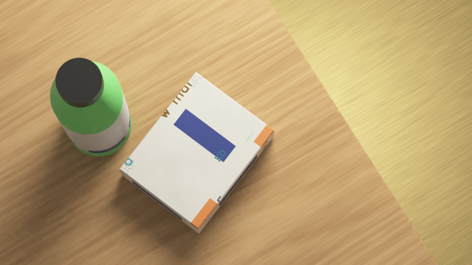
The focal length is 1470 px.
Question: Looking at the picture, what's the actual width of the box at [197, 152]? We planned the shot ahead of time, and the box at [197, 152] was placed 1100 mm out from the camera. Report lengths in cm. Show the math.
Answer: Distance ≈ 110.0 cm (from the question)
Endpoints: (157, 121), (237, 183)
Span in the image = √((237 − 157)² + (183 − 121)²) = 101 px
True span = distance × span in the image / focal length = 110.0 × 101 / 1470 = 7.6 cm
